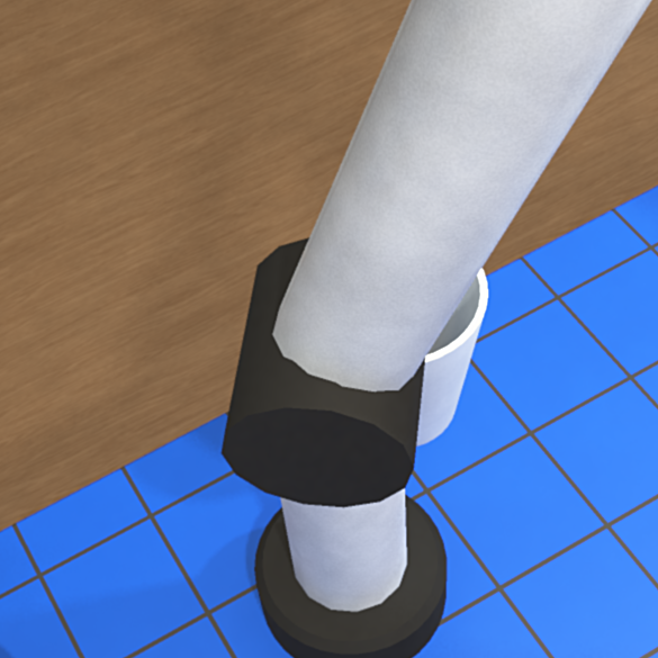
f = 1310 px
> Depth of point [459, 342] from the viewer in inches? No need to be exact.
22 inches
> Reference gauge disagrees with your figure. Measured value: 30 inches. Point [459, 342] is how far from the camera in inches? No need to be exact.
30 inches
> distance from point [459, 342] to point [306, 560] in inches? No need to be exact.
6 inches
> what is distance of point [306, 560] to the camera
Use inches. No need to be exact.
28 inches
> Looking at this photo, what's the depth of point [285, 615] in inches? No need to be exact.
29 inches
